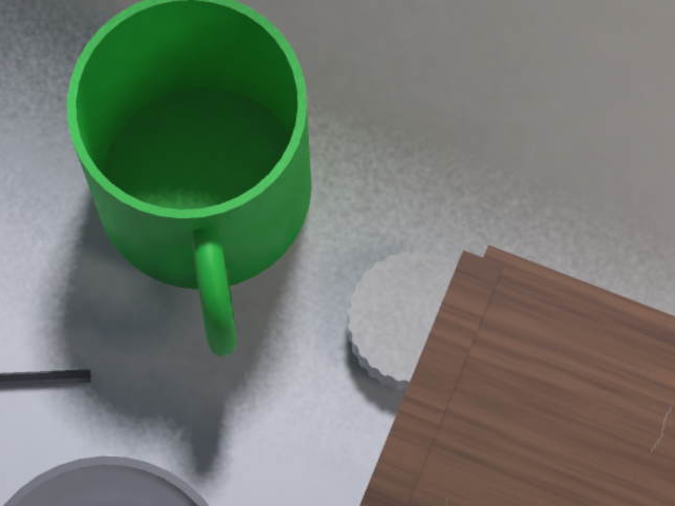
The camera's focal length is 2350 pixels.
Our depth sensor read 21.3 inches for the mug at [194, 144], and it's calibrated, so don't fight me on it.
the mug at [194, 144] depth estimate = 21.3 inches
